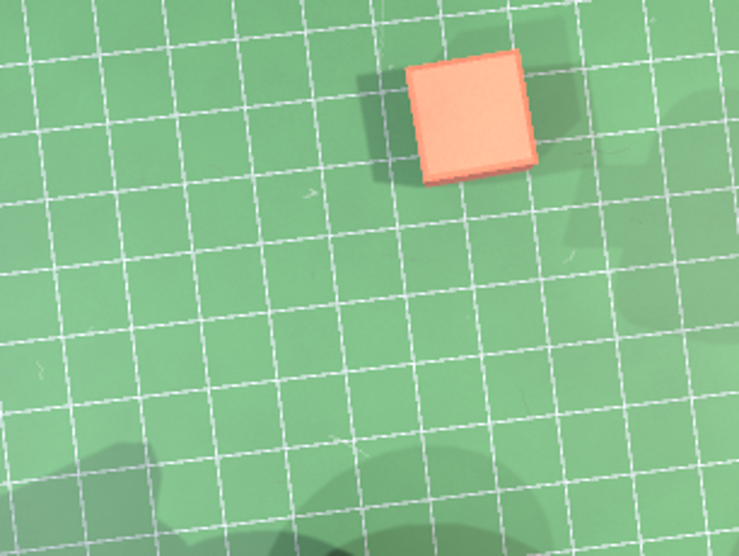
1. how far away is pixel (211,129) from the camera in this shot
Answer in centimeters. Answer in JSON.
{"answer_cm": 25.5}
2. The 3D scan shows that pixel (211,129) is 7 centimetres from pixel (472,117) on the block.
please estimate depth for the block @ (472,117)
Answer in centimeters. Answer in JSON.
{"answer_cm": 22.5}
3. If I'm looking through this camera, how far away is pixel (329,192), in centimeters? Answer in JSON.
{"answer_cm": 25.5}
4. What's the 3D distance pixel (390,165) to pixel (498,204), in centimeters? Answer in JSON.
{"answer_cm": 2.9}
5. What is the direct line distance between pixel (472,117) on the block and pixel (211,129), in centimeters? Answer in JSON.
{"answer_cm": 7}
